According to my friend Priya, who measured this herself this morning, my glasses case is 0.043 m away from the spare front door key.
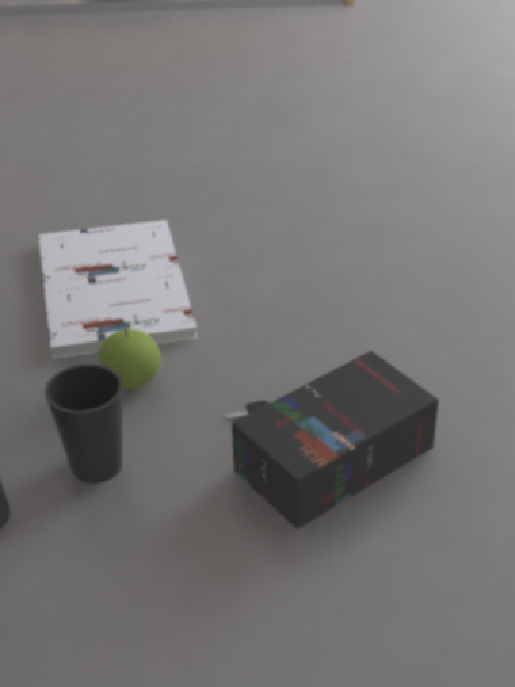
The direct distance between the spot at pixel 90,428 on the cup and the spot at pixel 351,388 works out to 0.241 m.
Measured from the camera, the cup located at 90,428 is 0.951 m away.
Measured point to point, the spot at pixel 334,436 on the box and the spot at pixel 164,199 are 0.553 m apart.
